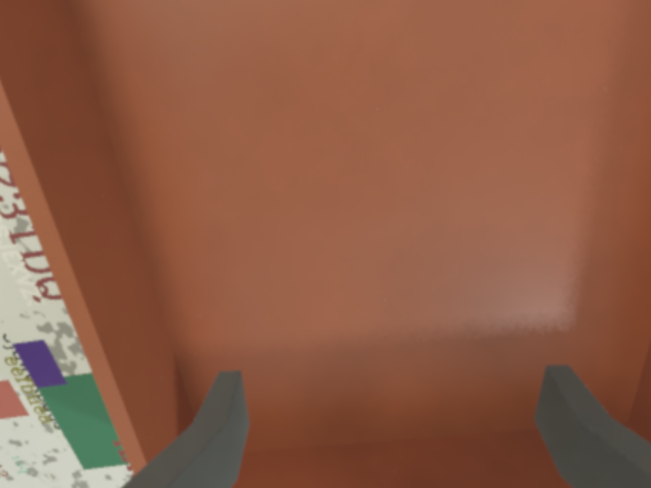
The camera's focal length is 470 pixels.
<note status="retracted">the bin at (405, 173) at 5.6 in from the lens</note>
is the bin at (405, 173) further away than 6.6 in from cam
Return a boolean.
True
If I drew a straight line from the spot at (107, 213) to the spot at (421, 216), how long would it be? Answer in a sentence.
Measured point to point, the spot at (107, 213) and the spot at (421, 216) are 5 in apart.
